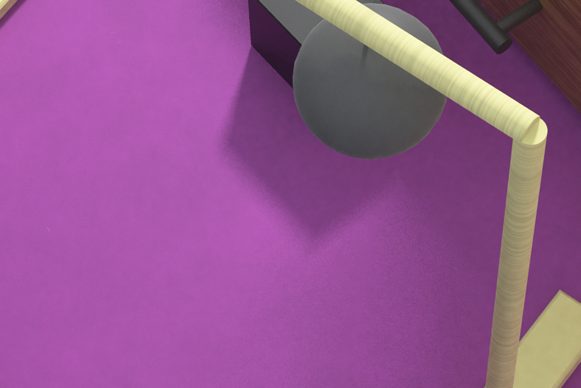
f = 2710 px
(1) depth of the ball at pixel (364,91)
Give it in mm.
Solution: 1128 mm, roughly.
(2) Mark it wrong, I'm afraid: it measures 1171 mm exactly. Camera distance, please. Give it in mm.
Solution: 1171 mm.
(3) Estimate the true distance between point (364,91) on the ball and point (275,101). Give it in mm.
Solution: I get 357 mm.
